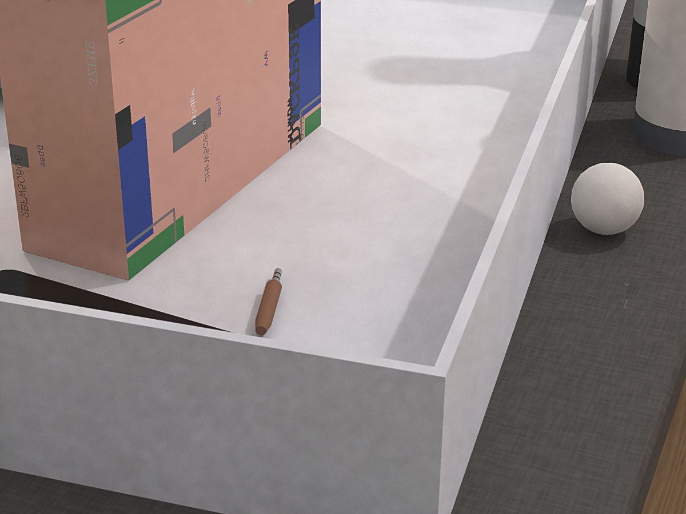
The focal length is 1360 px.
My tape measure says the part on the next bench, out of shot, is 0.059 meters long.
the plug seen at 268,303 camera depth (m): 0.589
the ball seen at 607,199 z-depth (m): 0.643
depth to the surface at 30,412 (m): 0.488
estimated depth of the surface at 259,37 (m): 0.677
